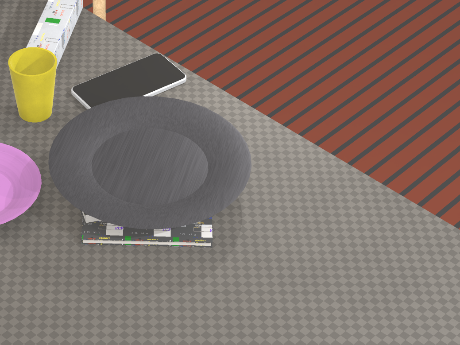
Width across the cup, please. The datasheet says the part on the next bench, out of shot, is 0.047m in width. 0.06m
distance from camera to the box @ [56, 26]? About 1.97m from the camera.
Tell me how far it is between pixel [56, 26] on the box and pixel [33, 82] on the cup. Roughly 0.2m.
